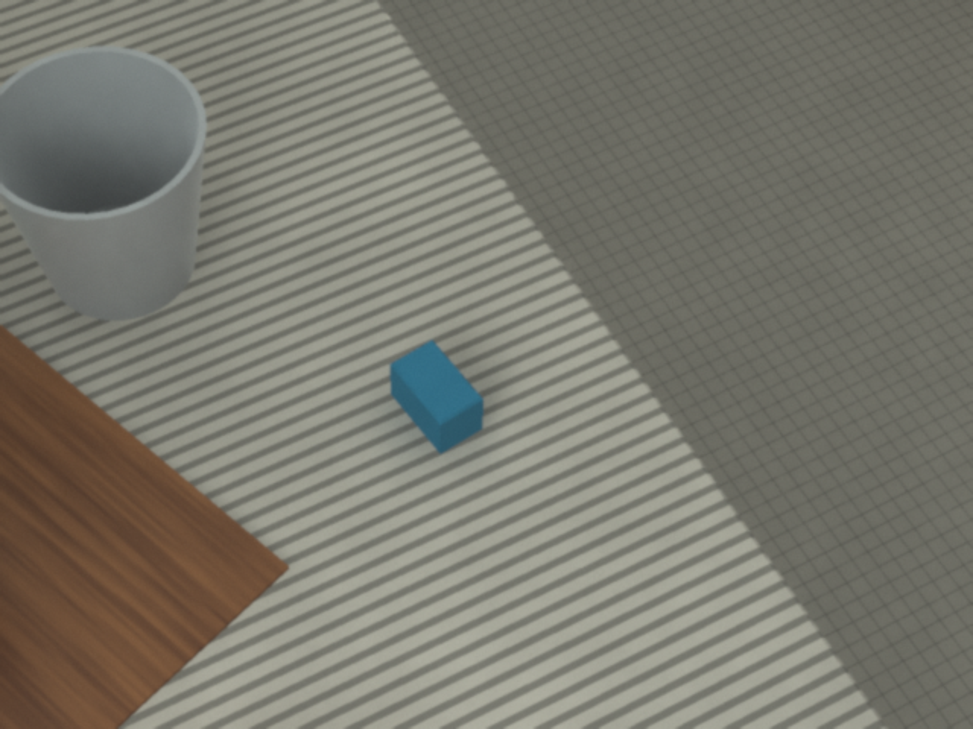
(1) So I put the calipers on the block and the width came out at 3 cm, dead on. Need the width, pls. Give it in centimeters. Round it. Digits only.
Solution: 3
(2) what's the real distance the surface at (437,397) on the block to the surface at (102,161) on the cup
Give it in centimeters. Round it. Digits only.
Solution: 20
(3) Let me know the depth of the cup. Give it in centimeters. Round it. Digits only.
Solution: 88
